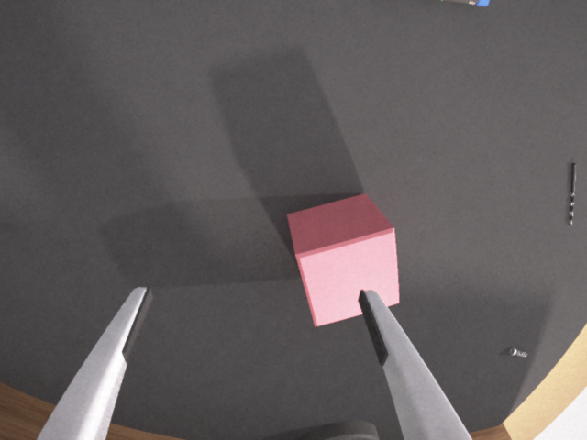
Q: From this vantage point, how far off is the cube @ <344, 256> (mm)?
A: 139 millimetres
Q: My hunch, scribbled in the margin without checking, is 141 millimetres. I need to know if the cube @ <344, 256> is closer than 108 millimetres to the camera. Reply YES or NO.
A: NO
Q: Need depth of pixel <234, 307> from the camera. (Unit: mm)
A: 201 millimetres
